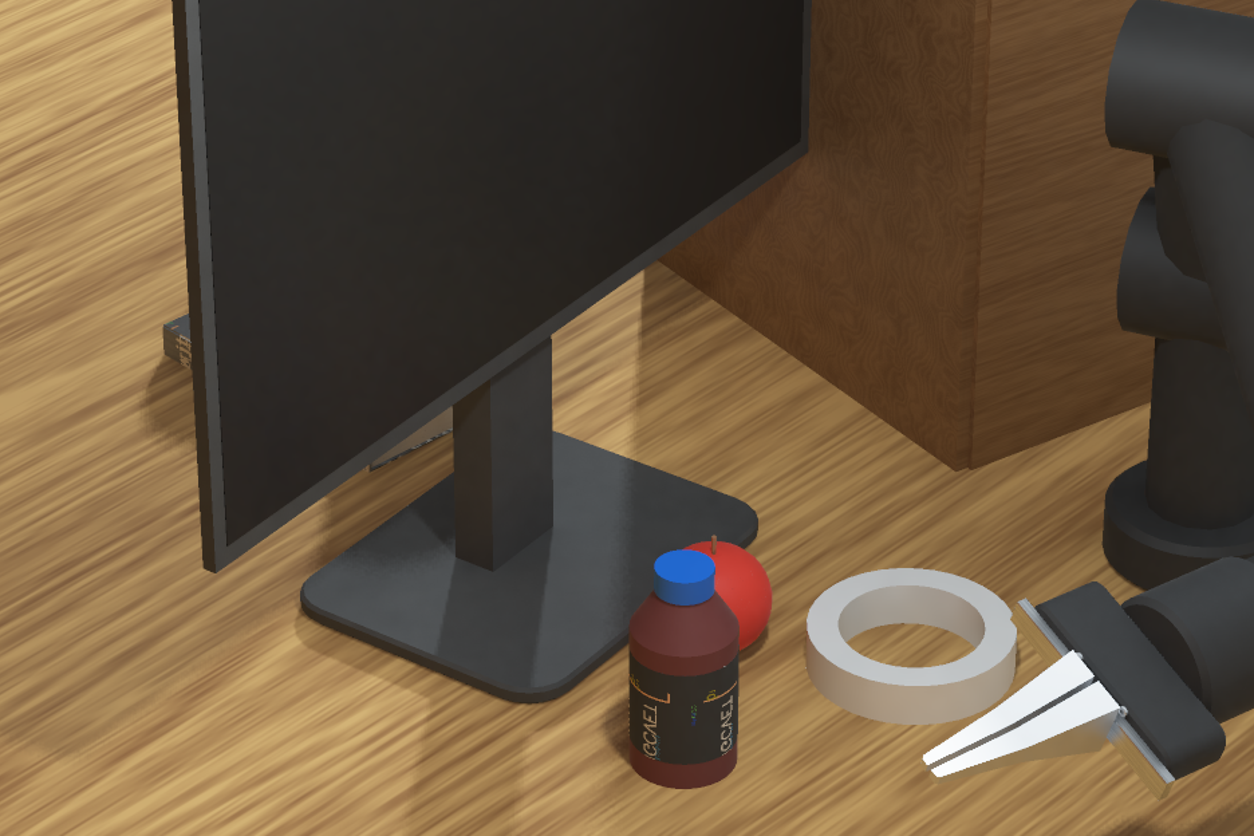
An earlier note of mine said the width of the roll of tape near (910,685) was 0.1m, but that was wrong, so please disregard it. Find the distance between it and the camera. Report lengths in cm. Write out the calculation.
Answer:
True span ≈ 10.7 cm
Edges: (807, 646), (1016, 646)
Span in the image = 1016 − 807 = 209 px
Focal length ≈ 4470 px
Distance from the camera = focal length × true span ÷ span in the image = 4470 × 10.7 ÷ 209 = 228.8 cm
